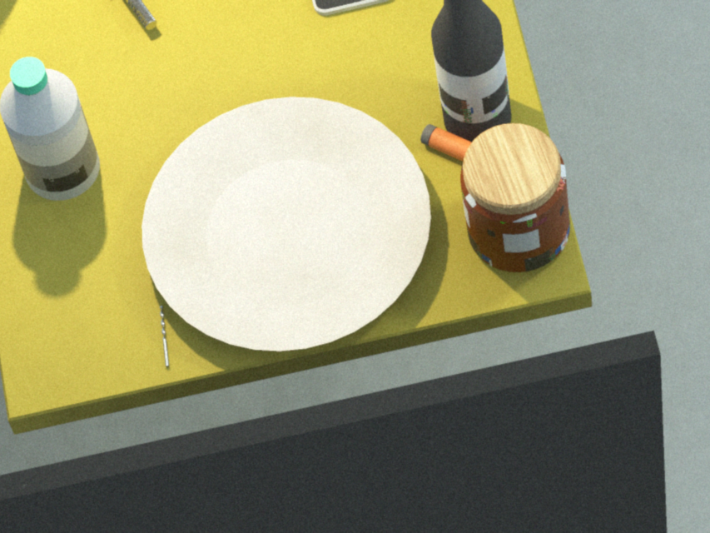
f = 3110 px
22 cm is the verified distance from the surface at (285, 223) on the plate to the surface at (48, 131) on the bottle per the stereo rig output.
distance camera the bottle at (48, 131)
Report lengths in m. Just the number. 2.62
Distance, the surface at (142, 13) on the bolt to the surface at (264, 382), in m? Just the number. 0.64
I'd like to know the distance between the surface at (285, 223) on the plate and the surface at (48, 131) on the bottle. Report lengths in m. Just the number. 0.22
